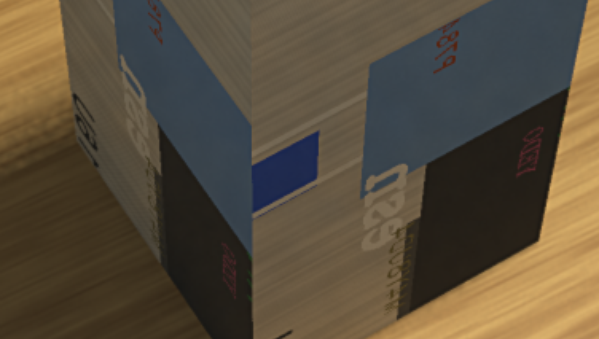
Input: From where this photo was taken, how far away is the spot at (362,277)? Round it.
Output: approx. 46 cm
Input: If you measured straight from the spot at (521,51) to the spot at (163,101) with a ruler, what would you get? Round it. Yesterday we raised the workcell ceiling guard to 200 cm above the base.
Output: approx. 6 cm
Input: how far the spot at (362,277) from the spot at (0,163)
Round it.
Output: approx. 9 cm
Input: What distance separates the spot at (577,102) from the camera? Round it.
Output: approx. 52 cm
